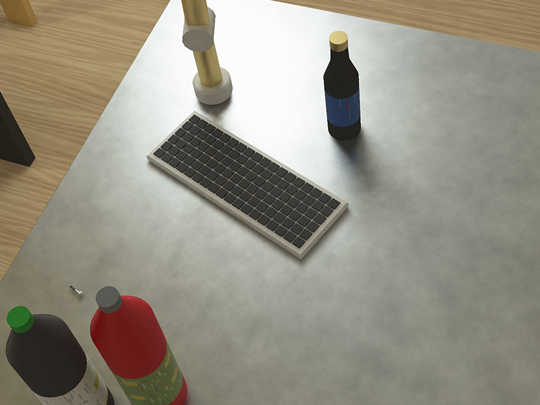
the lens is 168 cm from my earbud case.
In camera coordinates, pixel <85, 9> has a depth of 308 cm.
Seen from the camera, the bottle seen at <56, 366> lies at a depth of 119 cm.
